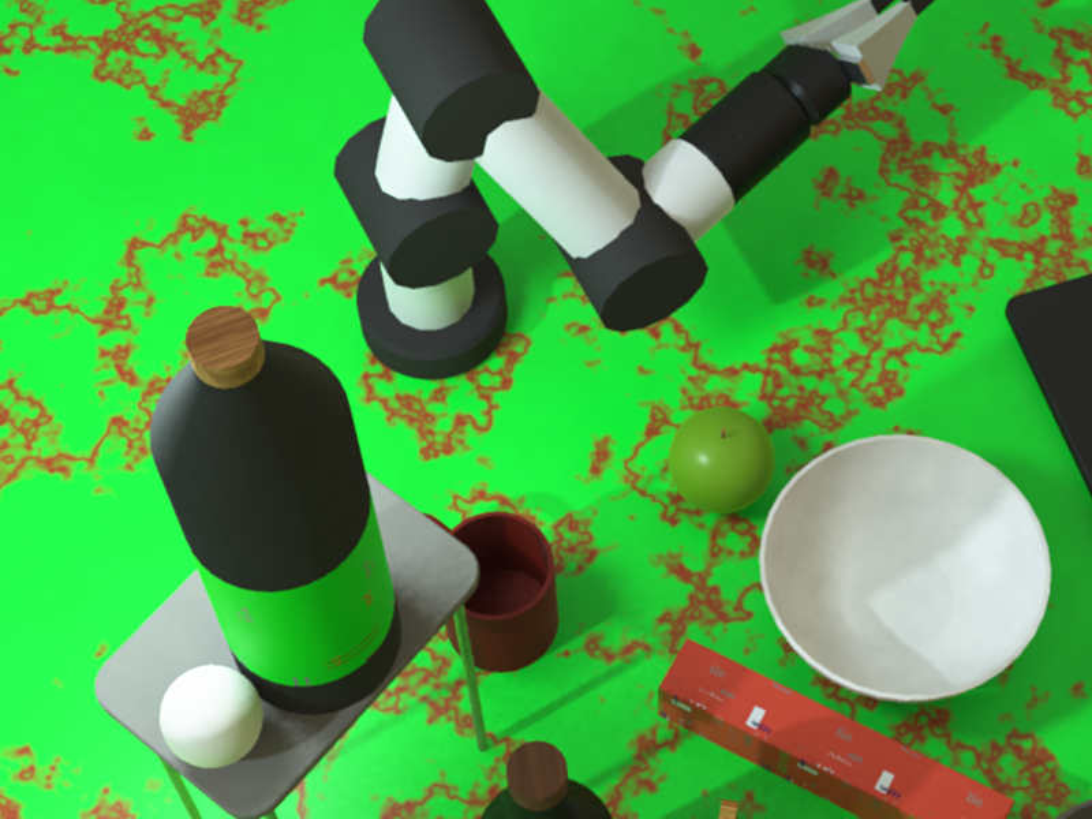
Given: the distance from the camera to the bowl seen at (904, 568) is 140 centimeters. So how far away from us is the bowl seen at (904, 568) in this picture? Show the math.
Depth = 140.0 cm, as given
There's nothing to calculate: the depth is 140.0 cm.
